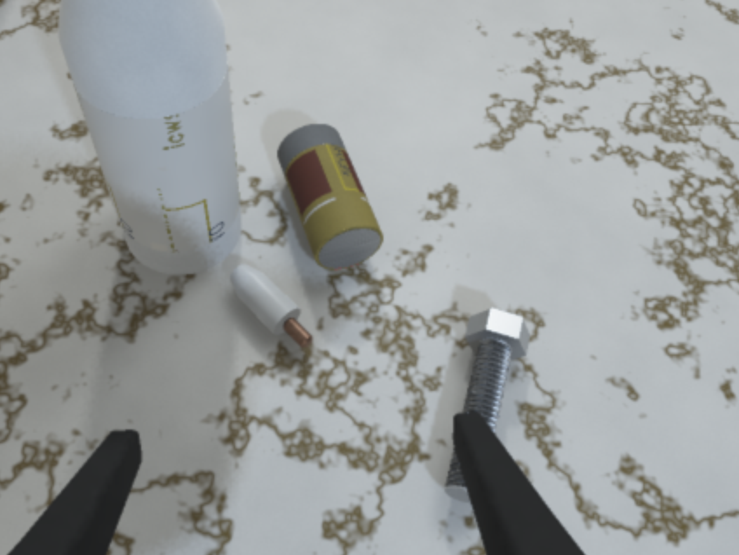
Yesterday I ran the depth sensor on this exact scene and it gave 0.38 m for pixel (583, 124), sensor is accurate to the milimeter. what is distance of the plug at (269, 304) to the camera 0.287 m
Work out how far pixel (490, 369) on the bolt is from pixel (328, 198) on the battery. 0.097 m
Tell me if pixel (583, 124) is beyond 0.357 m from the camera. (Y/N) Y
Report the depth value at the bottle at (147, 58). 0.21 m
